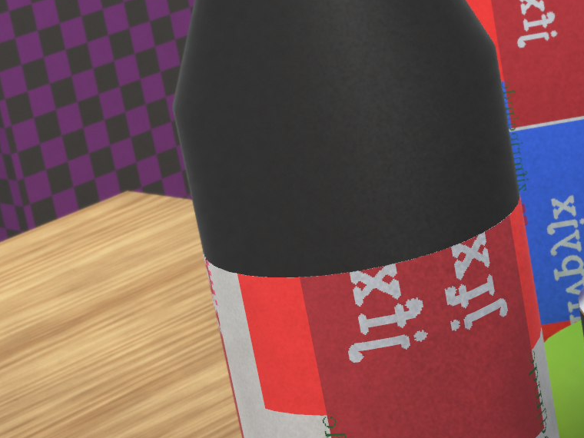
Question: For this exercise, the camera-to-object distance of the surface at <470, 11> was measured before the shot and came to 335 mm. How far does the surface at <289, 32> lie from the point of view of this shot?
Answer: roughly 317 mm

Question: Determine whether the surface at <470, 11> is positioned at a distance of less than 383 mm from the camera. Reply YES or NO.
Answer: YES

